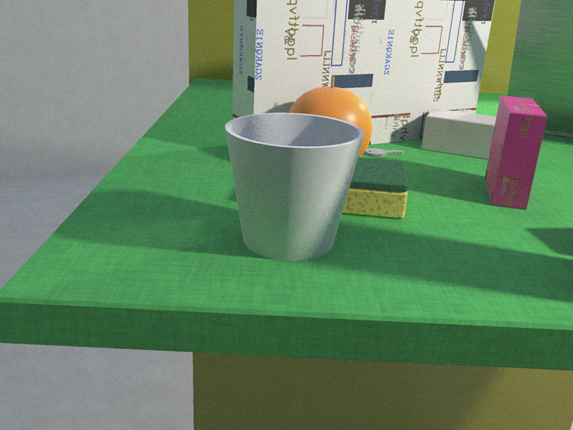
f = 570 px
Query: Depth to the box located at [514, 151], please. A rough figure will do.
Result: About 46 cm
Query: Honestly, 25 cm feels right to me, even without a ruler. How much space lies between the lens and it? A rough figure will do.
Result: About 46 cm
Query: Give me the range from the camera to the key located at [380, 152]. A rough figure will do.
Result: About 60 cm
